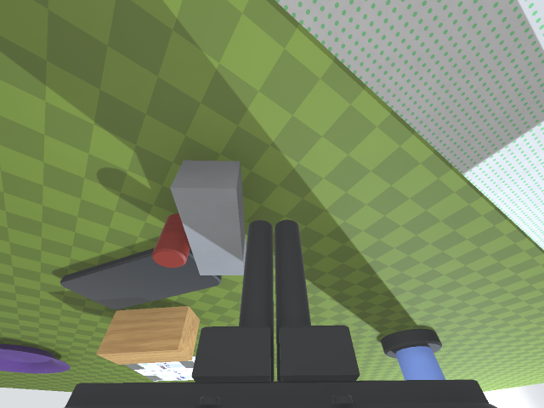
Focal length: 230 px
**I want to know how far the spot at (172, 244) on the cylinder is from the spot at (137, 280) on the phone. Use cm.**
11.3 centimetres

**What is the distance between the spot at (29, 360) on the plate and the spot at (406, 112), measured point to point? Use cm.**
112.9 centimetres

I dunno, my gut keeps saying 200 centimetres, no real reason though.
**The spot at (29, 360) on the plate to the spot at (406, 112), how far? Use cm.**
112.9 centimetres

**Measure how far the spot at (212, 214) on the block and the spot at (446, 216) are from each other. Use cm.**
18.5 centimetres

